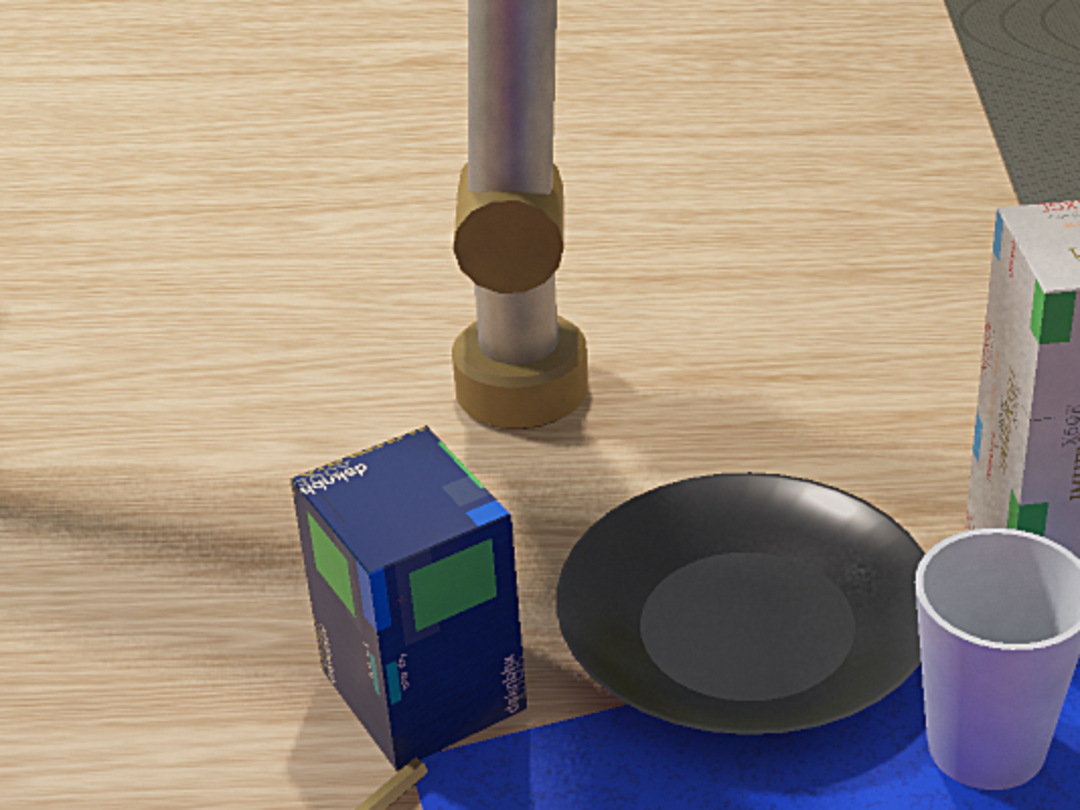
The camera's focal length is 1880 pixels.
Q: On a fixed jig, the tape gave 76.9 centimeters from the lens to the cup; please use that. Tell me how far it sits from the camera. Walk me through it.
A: Depth = 76.9 cm (your figure)
So the depth is 76.9 cm.
